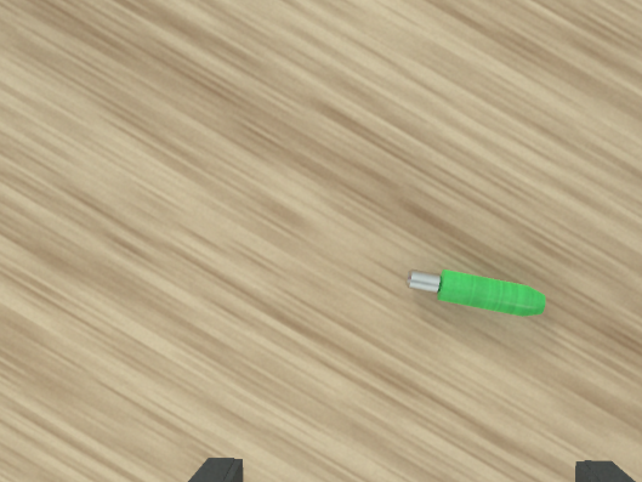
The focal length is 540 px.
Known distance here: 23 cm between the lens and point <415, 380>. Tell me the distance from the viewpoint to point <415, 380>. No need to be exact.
23 cm
